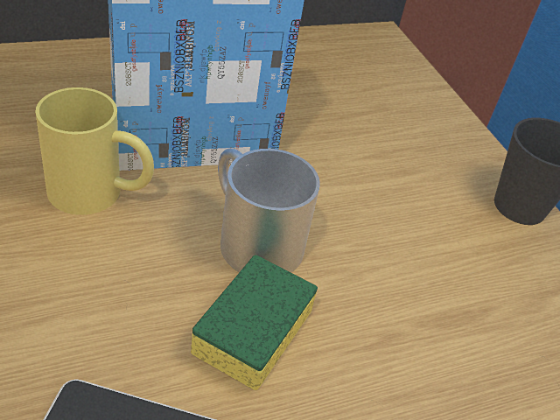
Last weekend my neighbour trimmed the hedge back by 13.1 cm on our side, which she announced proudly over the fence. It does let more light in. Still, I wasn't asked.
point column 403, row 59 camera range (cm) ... 91.1
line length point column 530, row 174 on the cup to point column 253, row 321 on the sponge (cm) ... 31.6
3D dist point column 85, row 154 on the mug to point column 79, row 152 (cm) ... 0.6
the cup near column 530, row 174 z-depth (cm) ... 65.3
